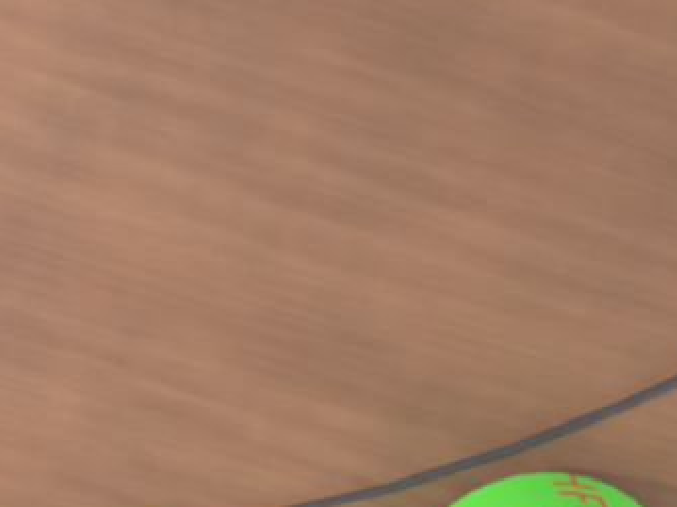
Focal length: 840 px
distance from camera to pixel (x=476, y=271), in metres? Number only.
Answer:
0.24
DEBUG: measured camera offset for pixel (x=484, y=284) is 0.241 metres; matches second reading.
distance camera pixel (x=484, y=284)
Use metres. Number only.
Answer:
0.241
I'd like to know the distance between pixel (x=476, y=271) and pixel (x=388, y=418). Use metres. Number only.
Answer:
0.053
